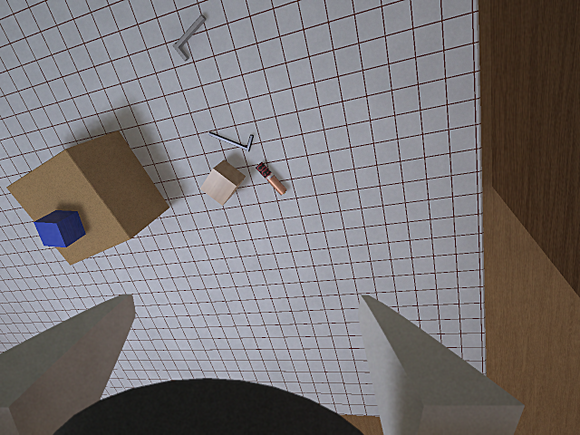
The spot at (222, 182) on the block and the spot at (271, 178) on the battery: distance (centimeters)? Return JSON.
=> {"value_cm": 5.6}
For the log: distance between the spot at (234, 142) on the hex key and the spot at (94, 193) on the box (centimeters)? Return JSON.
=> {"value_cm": 15.9}
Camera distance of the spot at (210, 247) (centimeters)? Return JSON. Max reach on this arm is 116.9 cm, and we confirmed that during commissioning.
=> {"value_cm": 47.9}
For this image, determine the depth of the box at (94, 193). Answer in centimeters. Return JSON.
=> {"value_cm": 37.1}
